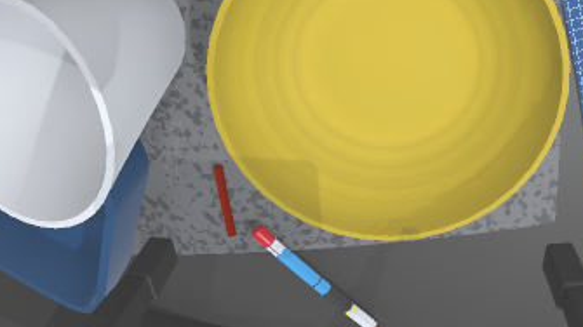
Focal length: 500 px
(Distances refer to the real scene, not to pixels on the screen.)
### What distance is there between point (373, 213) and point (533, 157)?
0.082m

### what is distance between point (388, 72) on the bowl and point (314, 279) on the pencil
0.137m

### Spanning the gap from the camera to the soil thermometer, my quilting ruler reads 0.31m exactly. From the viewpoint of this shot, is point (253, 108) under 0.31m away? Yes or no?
Yes

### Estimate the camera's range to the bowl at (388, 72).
0.228m

